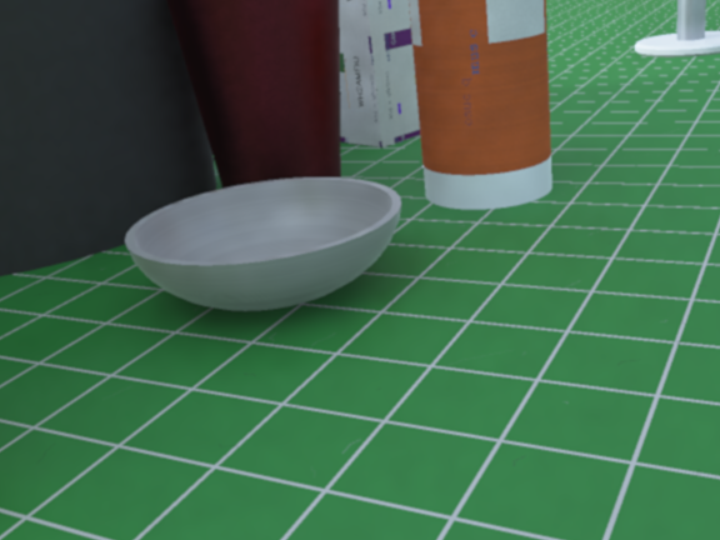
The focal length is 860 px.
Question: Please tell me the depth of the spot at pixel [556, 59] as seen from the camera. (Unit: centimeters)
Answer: 73.2

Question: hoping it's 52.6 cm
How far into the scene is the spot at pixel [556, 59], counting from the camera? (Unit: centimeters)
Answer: 73.2

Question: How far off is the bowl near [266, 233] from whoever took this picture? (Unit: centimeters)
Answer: 33.7

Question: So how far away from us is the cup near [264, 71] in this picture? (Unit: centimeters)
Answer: 35.5

